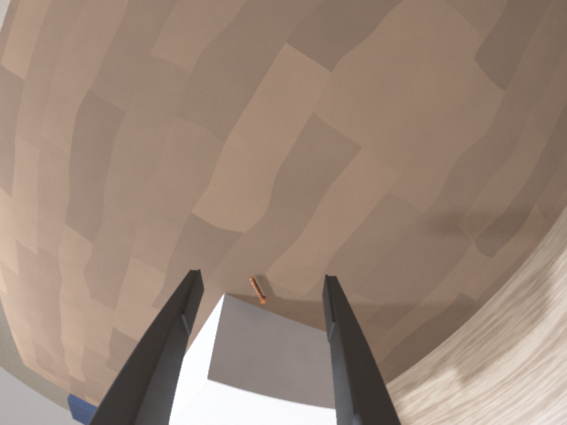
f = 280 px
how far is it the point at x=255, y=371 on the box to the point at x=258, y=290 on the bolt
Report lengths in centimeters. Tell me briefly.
Close to 6.8 cm.
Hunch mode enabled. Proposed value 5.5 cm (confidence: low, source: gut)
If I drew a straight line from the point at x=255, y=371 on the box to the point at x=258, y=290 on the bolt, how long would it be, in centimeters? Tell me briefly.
Straight line: 6.8 cm.
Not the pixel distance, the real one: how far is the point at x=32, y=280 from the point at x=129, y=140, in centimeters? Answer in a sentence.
That's roughly 24.6 cm.
